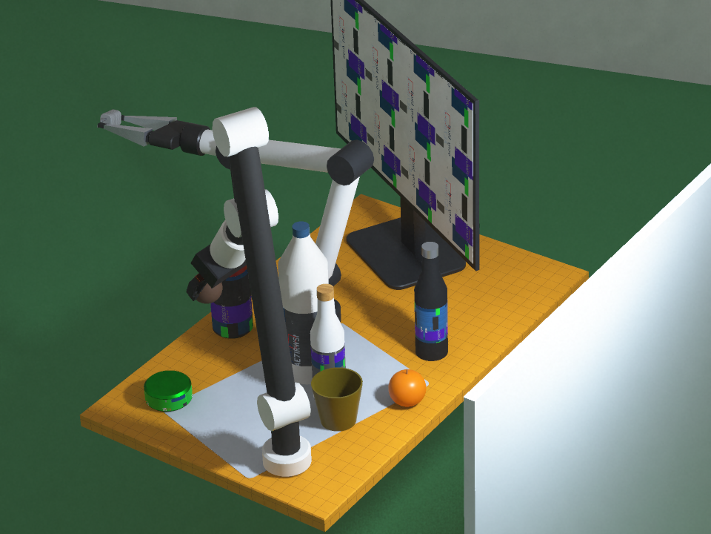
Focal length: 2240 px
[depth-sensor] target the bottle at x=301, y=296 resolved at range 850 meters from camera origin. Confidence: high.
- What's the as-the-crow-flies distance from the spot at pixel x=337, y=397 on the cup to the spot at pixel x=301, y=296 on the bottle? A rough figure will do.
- 0.2 meters
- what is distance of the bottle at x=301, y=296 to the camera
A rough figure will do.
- Roughly 3.9 meters. The 850 meters figure must have the wrong number or unit.
